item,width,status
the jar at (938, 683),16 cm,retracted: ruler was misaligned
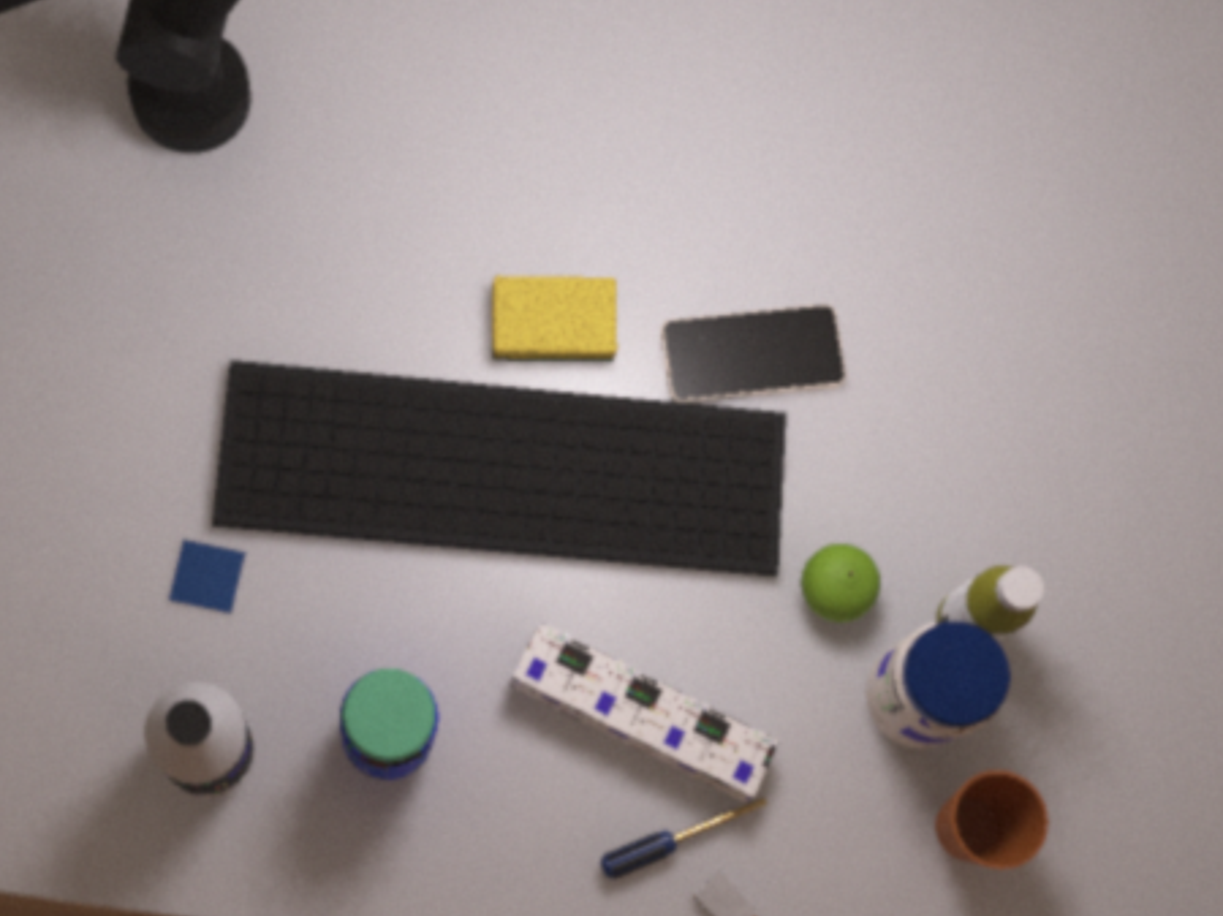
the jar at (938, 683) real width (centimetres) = 8
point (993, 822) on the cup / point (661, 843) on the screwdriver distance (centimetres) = 26
